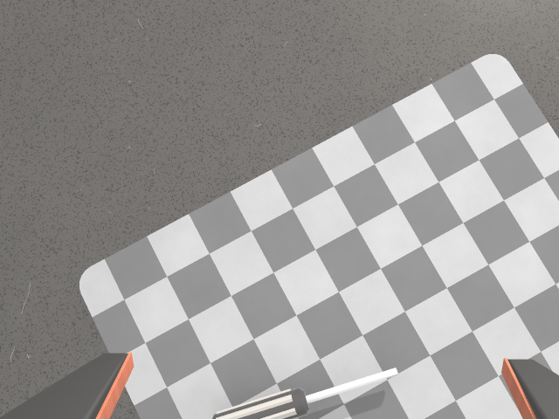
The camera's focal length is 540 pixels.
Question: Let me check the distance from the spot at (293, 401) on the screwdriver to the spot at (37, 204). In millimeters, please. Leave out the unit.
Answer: 274

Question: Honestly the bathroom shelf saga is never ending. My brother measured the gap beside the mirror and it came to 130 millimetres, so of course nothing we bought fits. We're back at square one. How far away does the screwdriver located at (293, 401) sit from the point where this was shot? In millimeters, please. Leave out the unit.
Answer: 414

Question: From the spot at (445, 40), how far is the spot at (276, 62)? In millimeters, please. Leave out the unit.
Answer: 152

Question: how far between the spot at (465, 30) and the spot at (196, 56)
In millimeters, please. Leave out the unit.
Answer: 242

